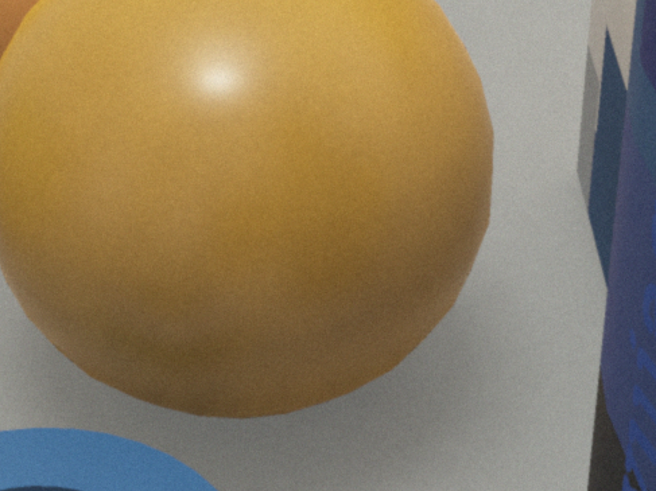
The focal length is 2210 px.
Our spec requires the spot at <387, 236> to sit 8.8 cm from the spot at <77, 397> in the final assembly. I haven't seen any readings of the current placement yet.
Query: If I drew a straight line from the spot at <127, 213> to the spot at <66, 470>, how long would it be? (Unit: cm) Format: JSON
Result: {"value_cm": 3.4}
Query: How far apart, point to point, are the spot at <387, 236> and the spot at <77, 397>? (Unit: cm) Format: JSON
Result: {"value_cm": 6.4}
